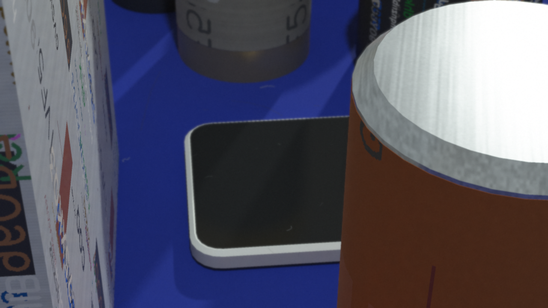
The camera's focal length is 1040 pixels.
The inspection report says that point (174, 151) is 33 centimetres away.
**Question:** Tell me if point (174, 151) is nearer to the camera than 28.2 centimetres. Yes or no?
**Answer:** No.

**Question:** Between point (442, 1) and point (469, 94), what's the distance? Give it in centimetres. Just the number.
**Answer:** 15.9

